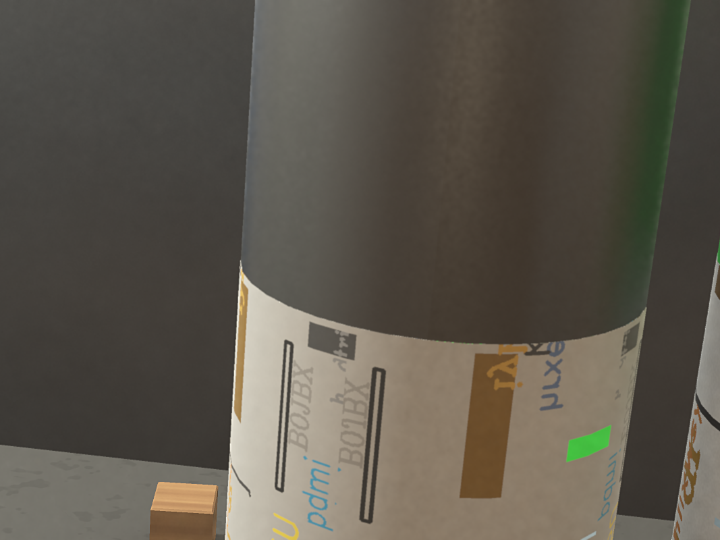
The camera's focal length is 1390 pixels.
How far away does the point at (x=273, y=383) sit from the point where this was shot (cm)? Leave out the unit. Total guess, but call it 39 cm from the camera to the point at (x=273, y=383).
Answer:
28.1
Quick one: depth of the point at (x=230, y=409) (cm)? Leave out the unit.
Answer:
85.5
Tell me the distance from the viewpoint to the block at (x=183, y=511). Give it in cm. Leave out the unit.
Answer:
47.4
